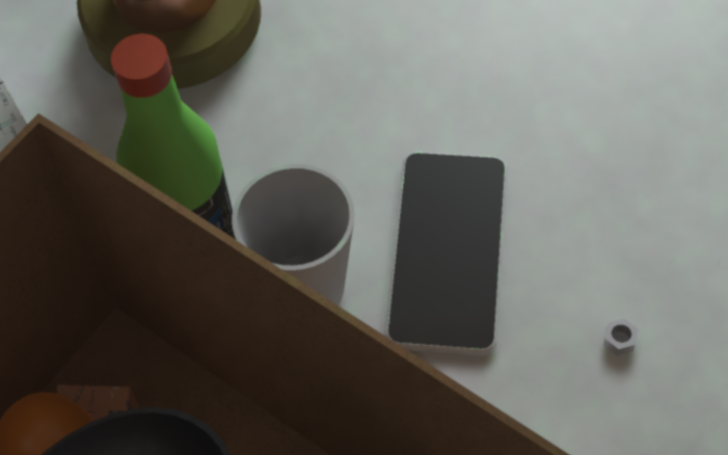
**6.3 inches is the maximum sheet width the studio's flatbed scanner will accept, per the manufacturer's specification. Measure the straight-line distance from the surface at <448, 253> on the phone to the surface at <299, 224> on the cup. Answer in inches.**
4 inches.

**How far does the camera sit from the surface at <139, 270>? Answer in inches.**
33.3 inches.

